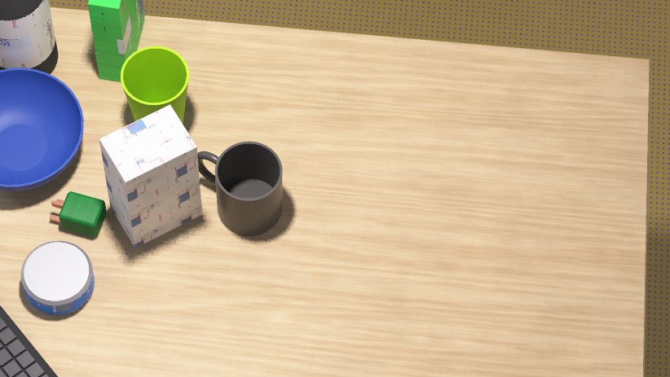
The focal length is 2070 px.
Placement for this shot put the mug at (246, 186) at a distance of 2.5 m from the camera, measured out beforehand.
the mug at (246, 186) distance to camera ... 2.5 m.
